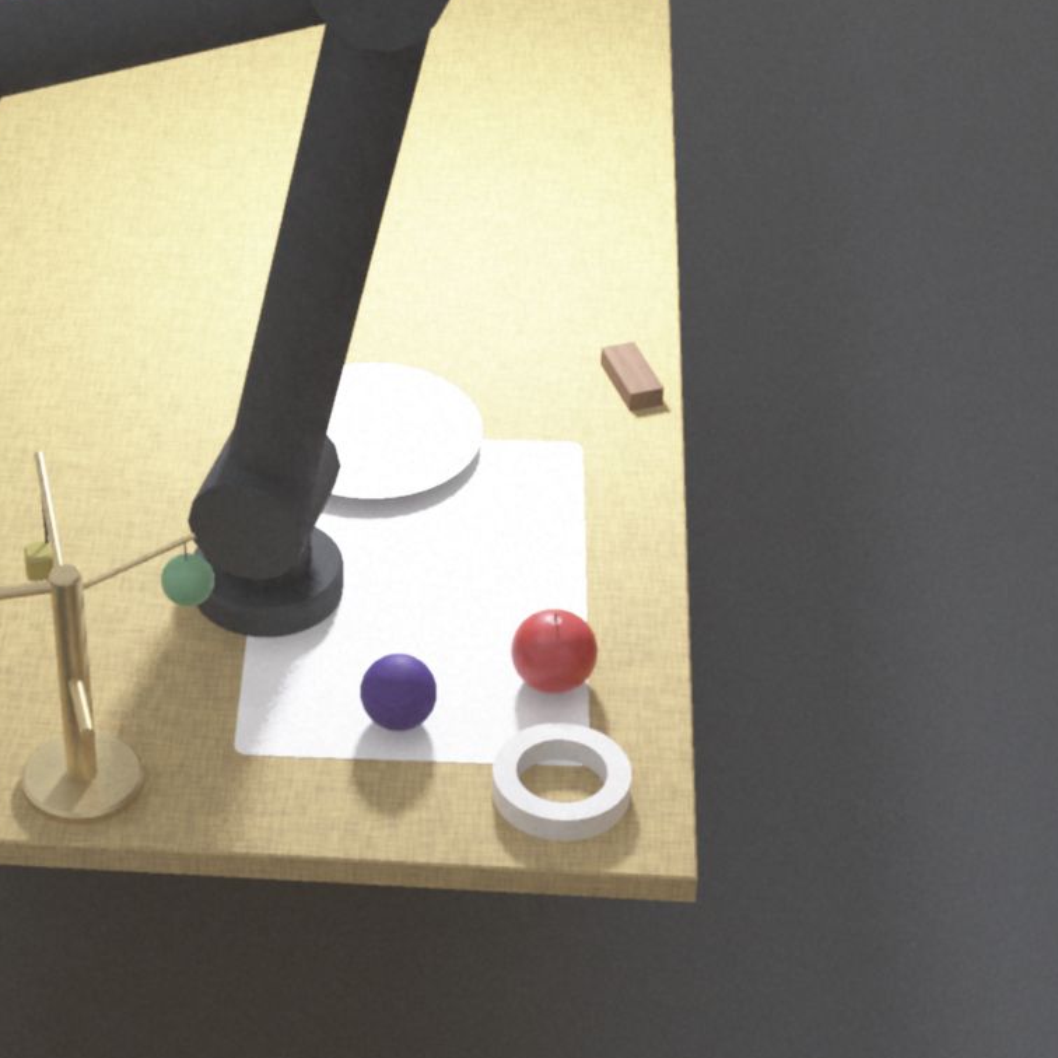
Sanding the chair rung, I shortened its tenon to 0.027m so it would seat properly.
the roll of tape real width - 0.11m
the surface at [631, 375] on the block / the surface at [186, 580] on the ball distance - 0.7m
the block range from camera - 2.8m
